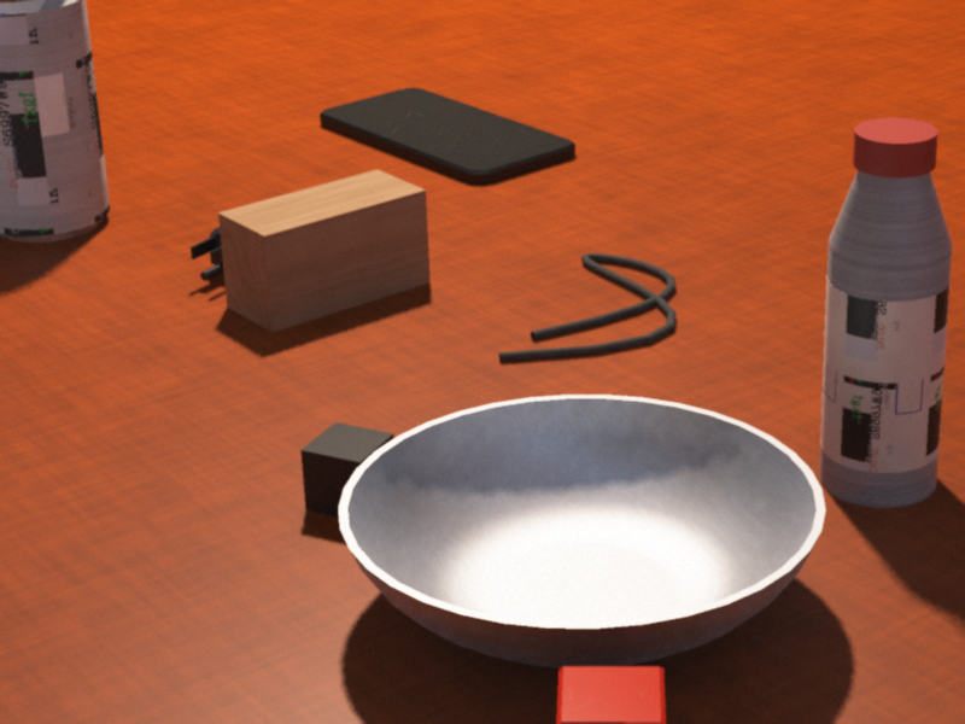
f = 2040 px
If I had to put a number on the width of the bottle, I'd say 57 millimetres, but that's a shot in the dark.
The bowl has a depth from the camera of 770 millimetres.
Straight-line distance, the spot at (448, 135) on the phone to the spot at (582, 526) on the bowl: 468 millimetres.
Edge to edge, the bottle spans 45 millimetres.
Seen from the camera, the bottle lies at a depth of 753 millimetres.
